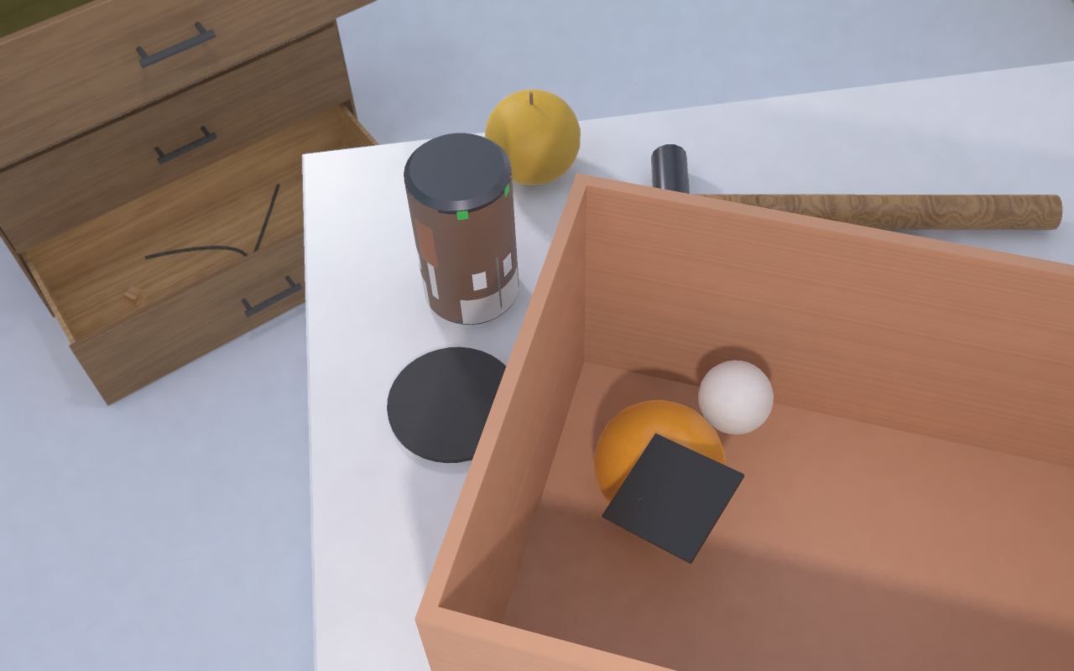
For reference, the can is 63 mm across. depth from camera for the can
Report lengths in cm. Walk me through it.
Real size = 6.3 cm (from the question)
Endpoints: (414, 232), (514, 225)
Size in pixels = √((514 − 414)² + (232 − 225)²) = 100 px
Focal length ≈ 1080 px
Depth = focal length × real size / size in pixels = 1080 × 6.3 / 100 = 68.0 cm
